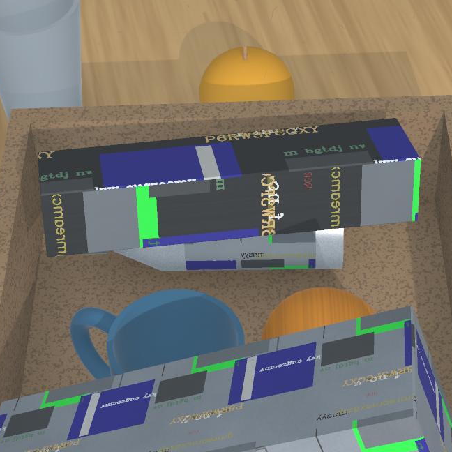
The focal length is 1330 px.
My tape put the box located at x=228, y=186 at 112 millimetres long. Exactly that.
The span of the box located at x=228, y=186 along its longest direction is 112 millimetres.
